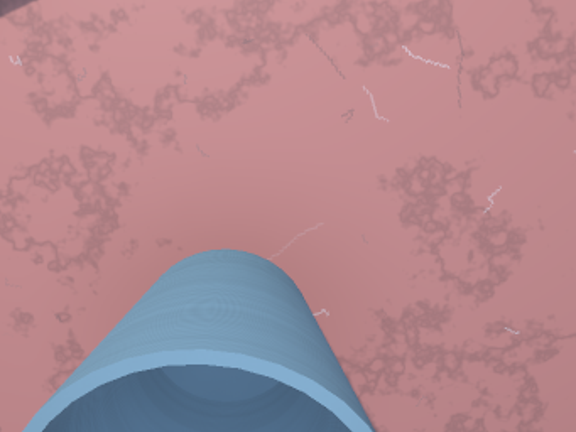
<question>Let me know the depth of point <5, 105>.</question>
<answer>7.4in</answer>
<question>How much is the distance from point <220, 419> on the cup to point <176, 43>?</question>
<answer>4.8in</answer>
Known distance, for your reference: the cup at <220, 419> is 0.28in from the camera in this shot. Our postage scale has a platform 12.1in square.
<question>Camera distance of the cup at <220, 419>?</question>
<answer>About 8.1in, going by the photo. Is 0.28in a typo?</answer>
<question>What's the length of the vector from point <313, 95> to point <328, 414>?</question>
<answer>3.7in</answer>
